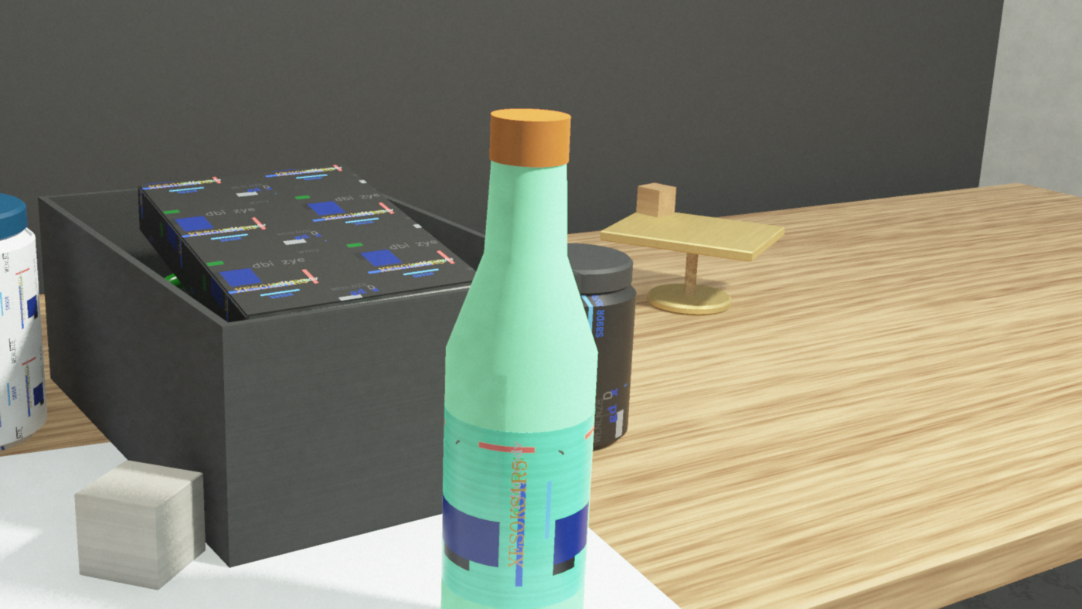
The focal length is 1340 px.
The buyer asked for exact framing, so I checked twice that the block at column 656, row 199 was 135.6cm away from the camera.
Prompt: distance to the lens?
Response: 135.6cm

